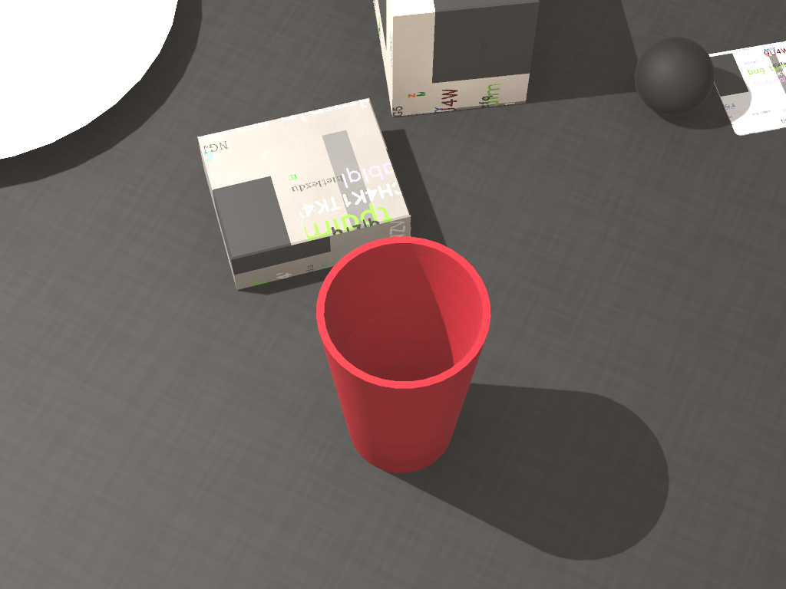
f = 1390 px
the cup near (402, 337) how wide 0.063 meters wide.
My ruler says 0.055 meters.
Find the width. 0.055 meters wide.
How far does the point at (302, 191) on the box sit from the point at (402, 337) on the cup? It comes to 0.083 meters.
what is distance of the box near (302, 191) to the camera The depth is 0.571 meters.
